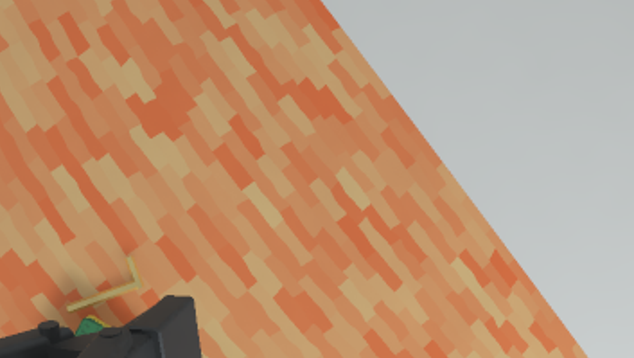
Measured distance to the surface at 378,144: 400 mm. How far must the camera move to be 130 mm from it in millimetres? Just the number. 270
